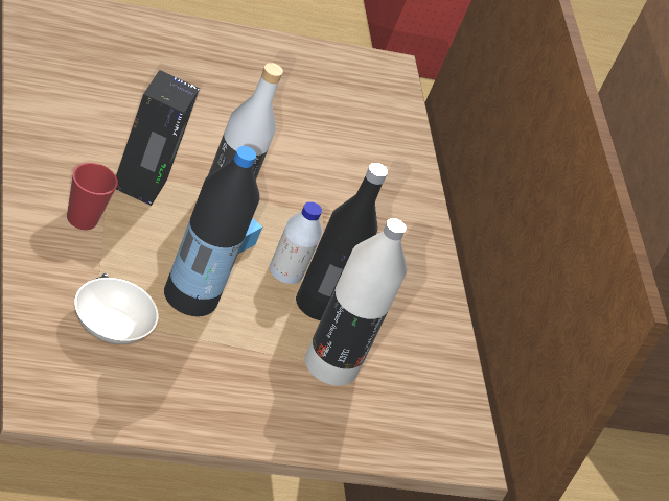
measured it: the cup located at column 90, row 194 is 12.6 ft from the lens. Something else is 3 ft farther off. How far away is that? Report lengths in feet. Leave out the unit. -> 15.6
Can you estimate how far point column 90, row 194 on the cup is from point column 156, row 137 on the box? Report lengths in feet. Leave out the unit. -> 0.6
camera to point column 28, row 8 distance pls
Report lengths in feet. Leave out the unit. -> 14.2
